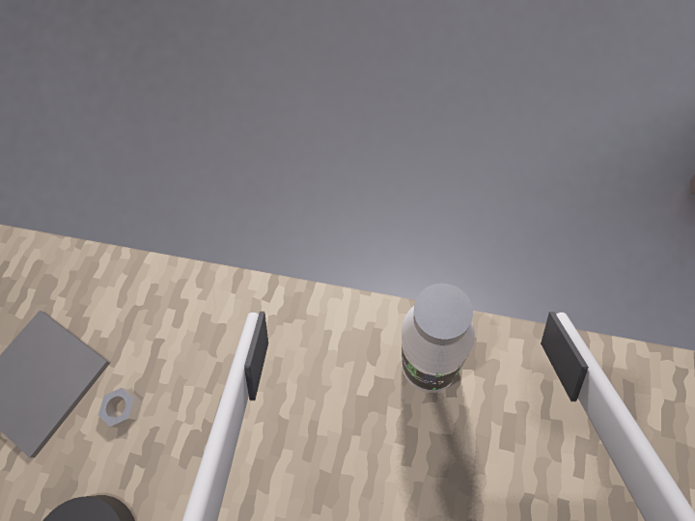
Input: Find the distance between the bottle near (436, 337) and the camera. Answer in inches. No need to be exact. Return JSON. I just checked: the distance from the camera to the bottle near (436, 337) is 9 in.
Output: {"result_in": 9}
